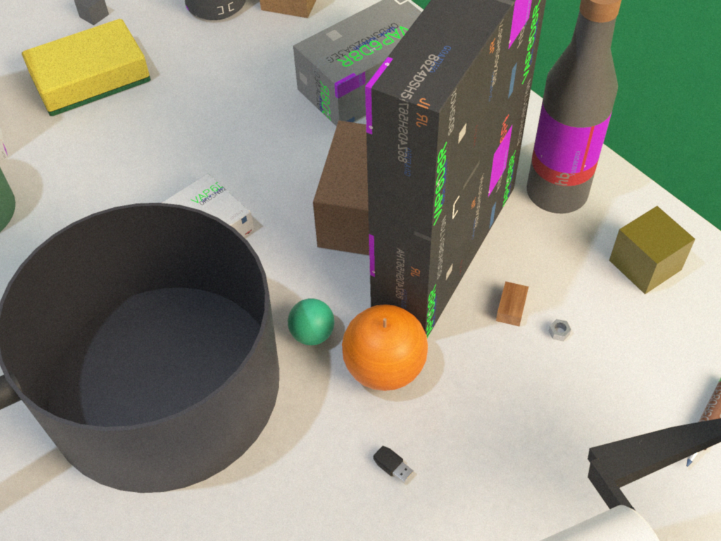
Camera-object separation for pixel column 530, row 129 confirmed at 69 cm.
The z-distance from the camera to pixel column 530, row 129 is 69 cm.
